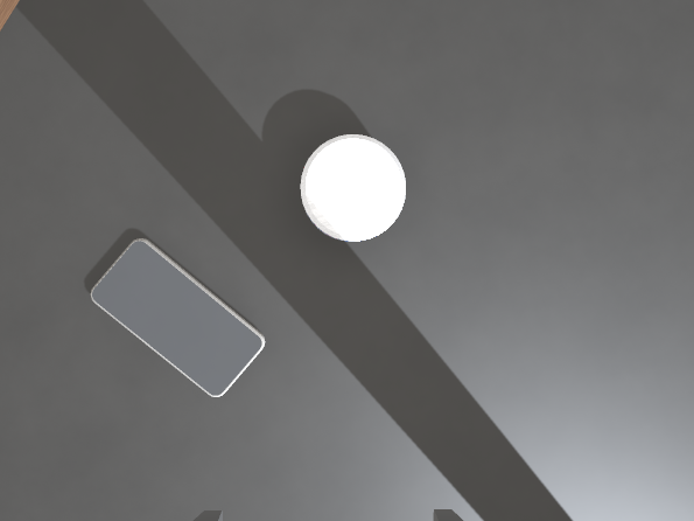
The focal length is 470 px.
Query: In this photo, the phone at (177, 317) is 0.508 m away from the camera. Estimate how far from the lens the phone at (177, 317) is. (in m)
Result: 0.508 m
